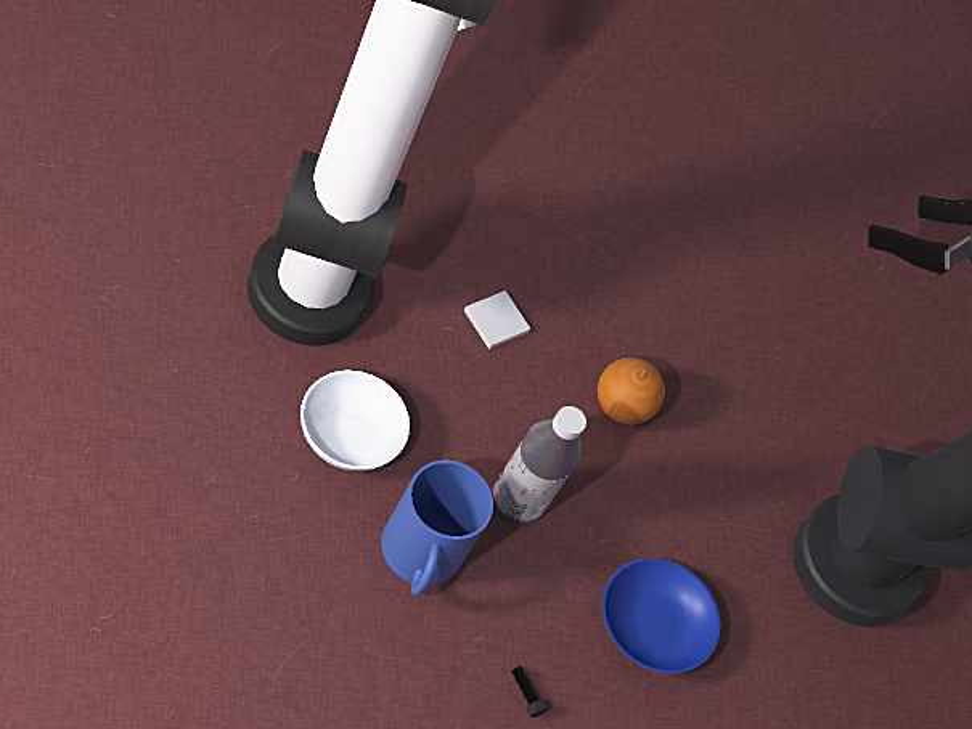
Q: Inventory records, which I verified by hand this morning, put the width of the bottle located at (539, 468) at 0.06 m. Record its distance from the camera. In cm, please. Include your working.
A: True size = 6.0 cm (as stated)
Edges: (517, 450), (564, 481)
Apparent size = sqrt((564 - 517)^2 + (481 - 450)^2) = 56 px
Focal length ≈ 2170 px
Distance from the camera = focal length * true size / apparent size = 2170 * 6.0 / 56 = 232.5 cm
